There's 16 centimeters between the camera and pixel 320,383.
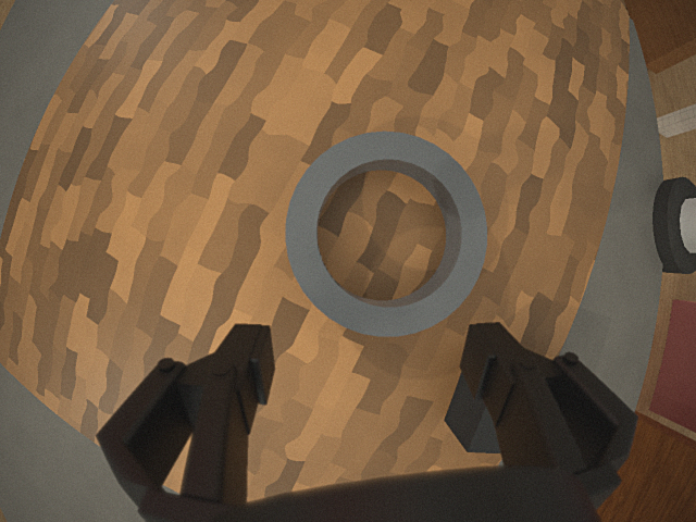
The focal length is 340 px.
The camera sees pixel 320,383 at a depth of 16 centimeters.
